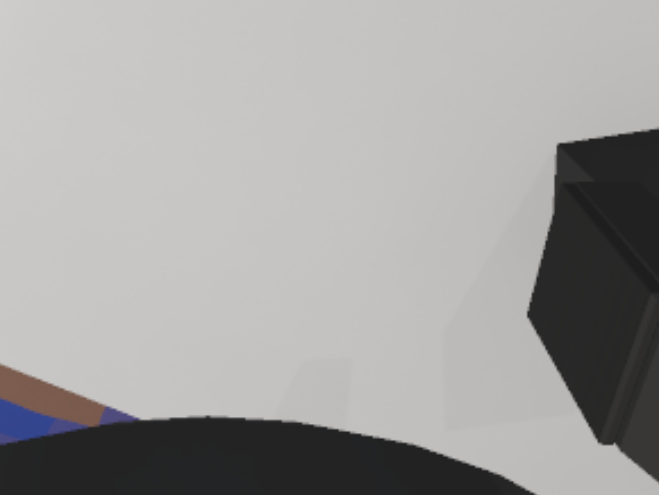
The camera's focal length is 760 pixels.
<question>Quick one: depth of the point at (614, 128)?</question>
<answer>160 mm</answer>
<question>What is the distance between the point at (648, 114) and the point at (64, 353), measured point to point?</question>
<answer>132 mm</answer>
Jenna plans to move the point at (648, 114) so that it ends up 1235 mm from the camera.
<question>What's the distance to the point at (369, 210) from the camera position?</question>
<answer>161 mm</answer>
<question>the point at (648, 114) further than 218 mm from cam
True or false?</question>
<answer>false</answer>
